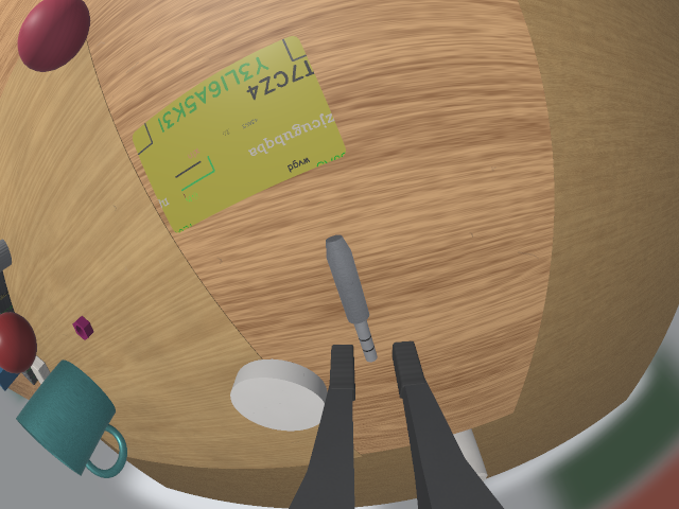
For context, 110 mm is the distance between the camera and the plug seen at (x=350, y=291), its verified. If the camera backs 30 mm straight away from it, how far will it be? 140 mm
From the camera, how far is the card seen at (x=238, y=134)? 93 mm
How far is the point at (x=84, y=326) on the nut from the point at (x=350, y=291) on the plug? 196 mm
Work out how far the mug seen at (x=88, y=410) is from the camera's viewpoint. 147 mm
